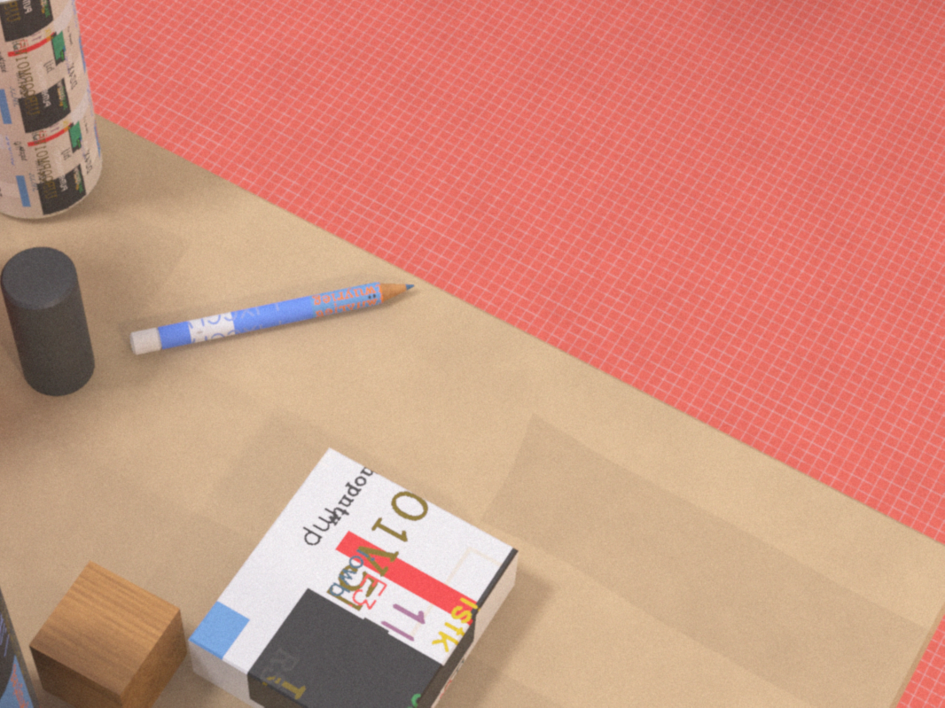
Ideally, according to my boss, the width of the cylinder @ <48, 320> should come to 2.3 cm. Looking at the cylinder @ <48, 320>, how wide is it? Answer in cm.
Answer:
about 2.7 cm
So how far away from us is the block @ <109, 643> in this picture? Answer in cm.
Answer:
about 69.2 cm
